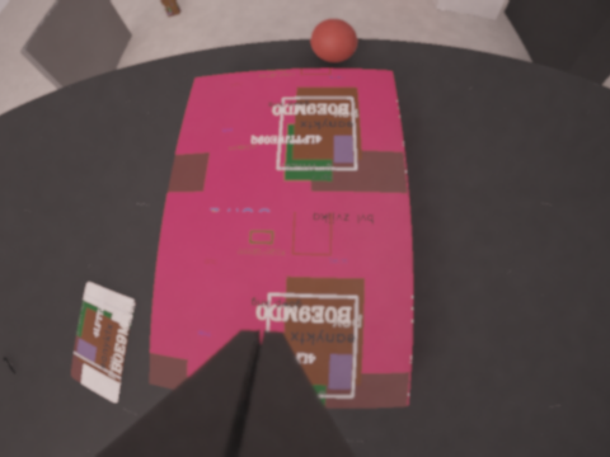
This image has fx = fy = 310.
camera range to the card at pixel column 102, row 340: 7.5 inches
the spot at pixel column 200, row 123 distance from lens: 8.2 inches
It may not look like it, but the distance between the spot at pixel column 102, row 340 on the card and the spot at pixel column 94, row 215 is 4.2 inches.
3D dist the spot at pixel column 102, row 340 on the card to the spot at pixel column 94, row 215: 4.2 inches
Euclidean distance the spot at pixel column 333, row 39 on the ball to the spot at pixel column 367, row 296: 7.6 inches
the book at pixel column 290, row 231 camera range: 7.2 inches
